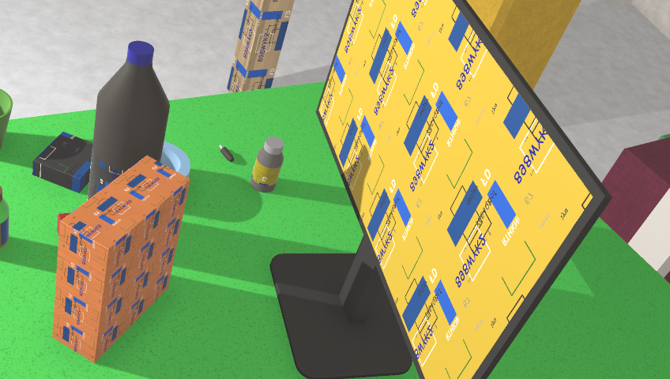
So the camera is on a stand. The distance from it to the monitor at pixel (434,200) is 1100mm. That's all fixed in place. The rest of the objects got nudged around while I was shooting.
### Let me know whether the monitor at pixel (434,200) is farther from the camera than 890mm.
yep

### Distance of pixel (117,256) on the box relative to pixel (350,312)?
487mm

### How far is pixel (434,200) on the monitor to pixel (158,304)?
553mm

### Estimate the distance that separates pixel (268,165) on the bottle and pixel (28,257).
509mm

